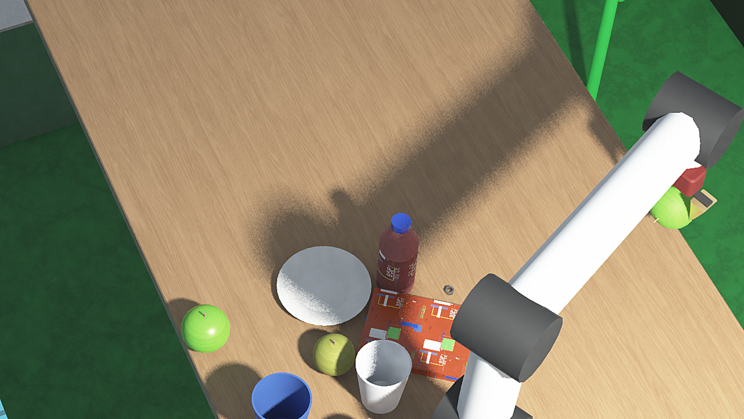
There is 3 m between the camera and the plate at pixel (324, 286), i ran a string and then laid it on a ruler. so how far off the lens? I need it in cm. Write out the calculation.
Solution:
Depth = 300.0 cm (from the question)
Answer: 300.0 cm
